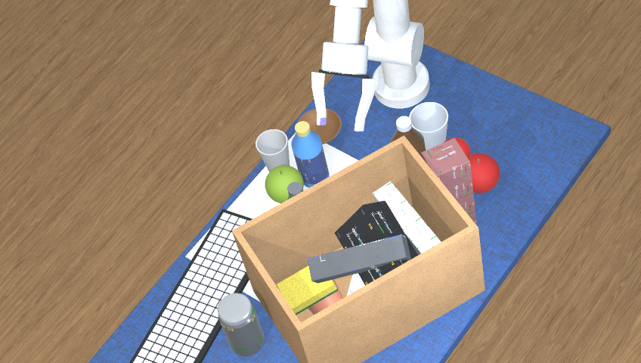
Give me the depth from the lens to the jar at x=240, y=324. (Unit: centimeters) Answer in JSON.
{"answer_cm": 267}

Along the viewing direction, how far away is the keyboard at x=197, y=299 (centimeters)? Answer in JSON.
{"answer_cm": 284}

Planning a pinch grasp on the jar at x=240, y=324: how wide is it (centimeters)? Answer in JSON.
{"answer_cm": 7}

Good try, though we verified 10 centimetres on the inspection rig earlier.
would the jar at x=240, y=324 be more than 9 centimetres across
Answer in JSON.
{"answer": true}

